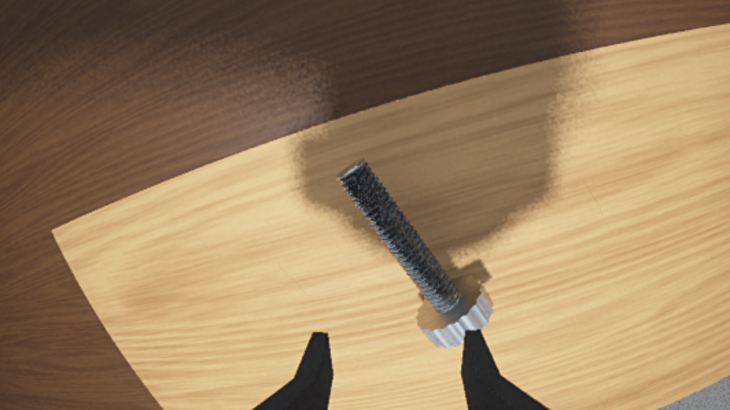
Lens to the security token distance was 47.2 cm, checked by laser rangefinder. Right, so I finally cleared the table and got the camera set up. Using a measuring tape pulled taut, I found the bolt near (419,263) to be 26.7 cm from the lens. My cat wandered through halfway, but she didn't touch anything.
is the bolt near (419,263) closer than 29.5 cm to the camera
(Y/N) Y.
